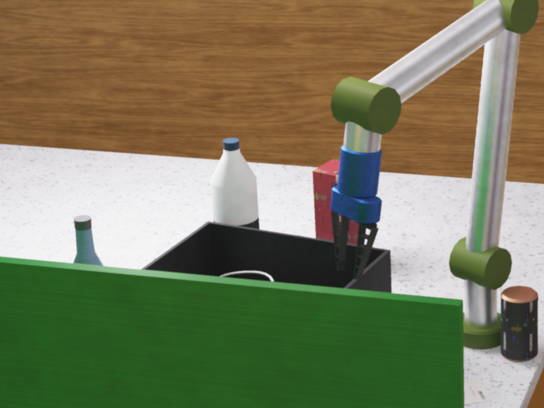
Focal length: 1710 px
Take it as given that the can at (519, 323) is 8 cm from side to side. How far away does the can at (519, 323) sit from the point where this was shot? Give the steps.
True span = 8.0 cm (as stated)
Edge pixels: (500, 323), (538, 323)
Span in pixels = 538 - 500 = 38 px
Distance = focal length × true span / span in pixels = 1710 × 8.0 / 38 = 360.0 cm
